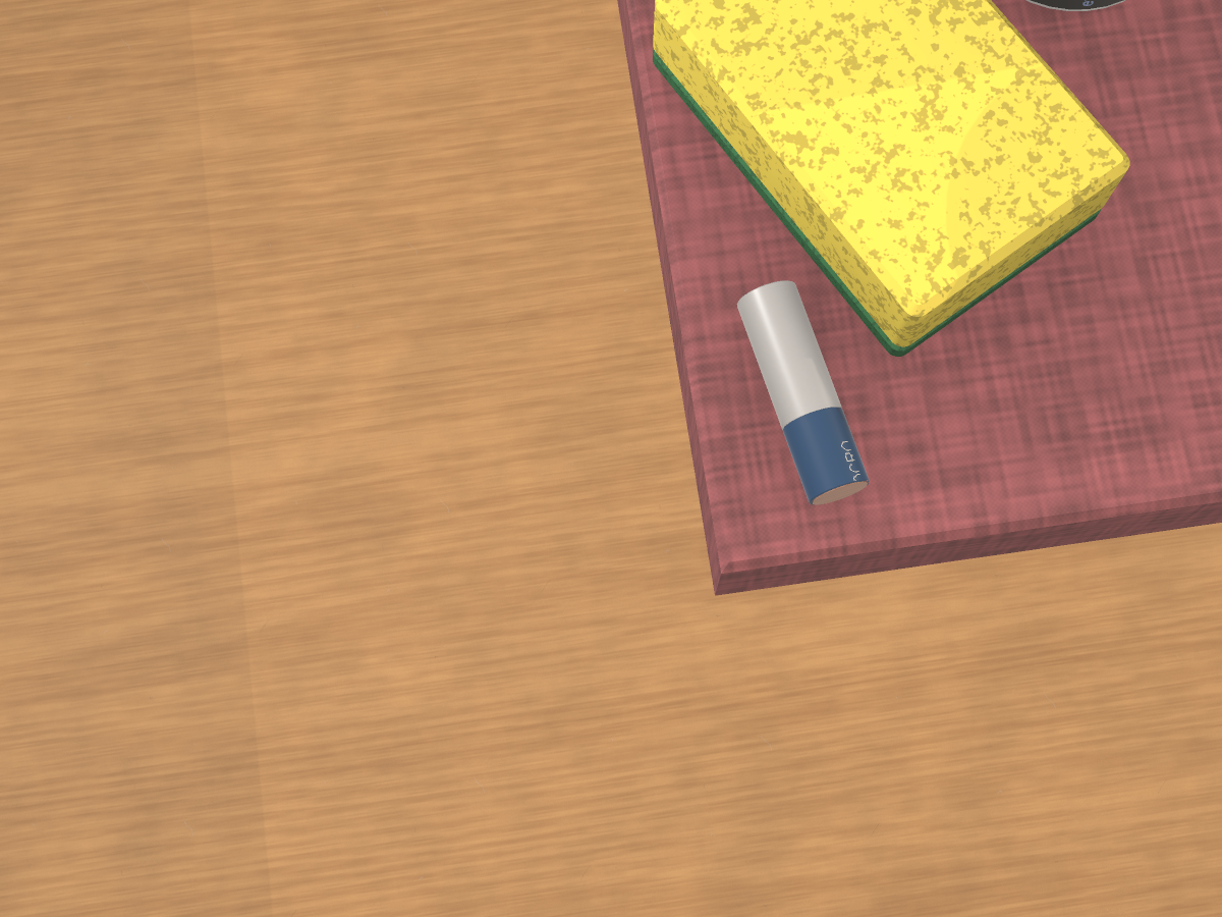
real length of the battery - 51mm
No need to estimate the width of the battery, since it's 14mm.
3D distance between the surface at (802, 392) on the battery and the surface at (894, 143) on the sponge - 60mm
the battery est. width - 14mm
